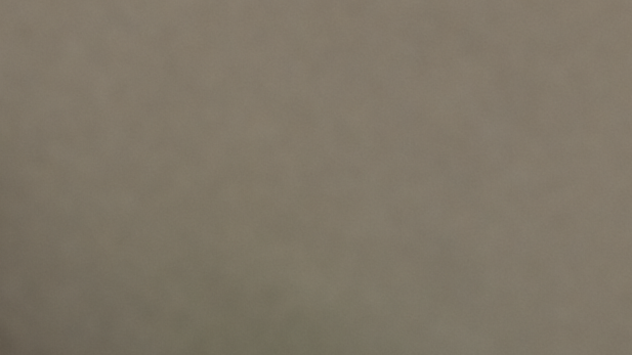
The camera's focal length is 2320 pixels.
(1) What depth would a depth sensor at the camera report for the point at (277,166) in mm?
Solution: 739
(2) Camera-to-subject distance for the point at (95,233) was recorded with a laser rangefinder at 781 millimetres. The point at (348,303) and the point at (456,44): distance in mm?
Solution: 122
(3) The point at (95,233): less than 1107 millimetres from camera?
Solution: Yep
